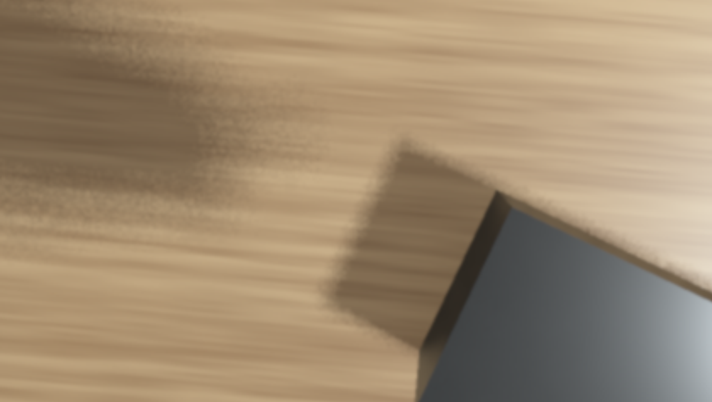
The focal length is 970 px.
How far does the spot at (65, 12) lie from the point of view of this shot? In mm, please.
~329 millimetres
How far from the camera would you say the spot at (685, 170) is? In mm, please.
~315 millimetres
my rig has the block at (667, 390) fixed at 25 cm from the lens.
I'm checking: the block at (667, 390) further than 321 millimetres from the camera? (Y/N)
N
